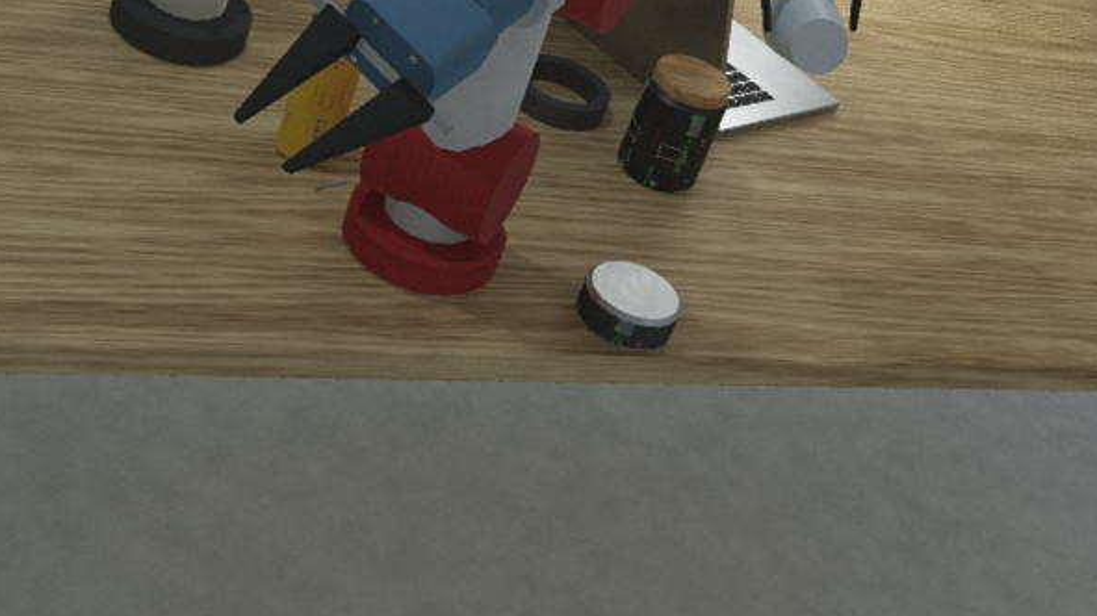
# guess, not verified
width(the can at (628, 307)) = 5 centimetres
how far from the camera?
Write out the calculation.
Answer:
True span: about 8.1 cm
Edge pixels: (584, 286), (673, 327)
Span in pixels = sqrt((673 - 584)^2 + (327 - 286)^2) = 98 px
Focal length: about 1930 px
Depth = focal length * true span / span in pixels = 1930 * 8.1 / 98 = 159.5 cm
